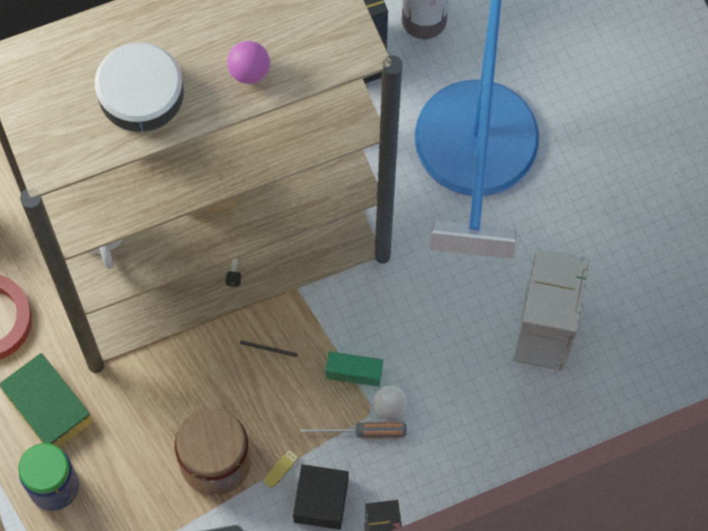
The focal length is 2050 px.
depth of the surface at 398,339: 2.55 meters.
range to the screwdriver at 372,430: 2.49 meters.
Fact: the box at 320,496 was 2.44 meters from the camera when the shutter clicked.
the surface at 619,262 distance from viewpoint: 2.59 meters.
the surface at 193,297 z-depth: 2.56 meters.
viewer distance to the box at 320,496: 2.44 meters.
